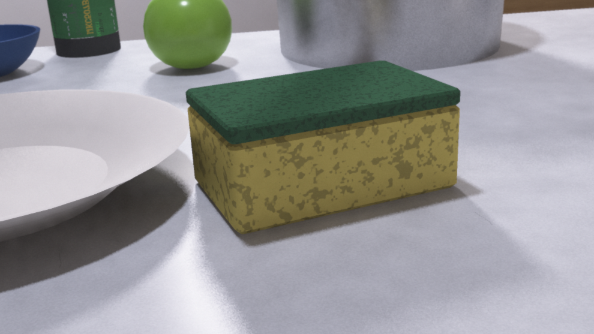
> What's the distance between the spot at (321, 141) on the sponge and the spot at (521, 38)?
From the spot at (321, 141) on the sponge to the spot at (521, 38) it is 34.8 centimetres.
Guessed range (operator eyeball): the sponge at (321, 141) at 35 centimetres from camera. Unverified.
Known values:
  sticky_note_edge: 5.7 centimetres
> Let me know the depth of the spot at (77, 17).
In camera coordinates, the spot at (77, 17) has a depth of 53.9 centimetres.
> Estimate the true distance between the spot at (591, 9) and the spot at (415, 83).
As the crow flies, the spot at (591, 9) to the spot at (415, 83) is 44.2 centimetres.
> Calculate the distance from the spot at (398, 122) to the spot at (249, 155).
The Euclidean distance from the spot at (398, 122) to the spot at (249, 155) measures 5.8 centimetres.
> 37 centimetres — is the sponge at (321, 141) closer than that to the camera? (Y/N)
Y
